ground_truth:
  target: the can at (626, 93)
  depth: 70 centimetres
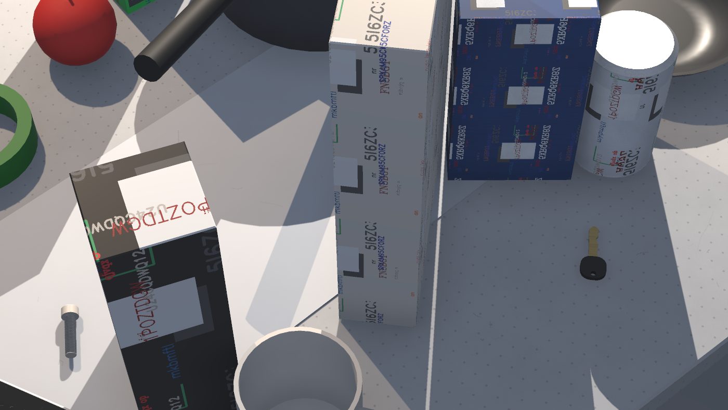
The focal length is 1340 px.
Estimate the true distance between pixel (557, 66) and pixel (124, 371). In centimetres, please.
27.1
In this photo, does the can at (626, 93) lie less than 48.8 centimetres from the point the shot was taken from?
Nope
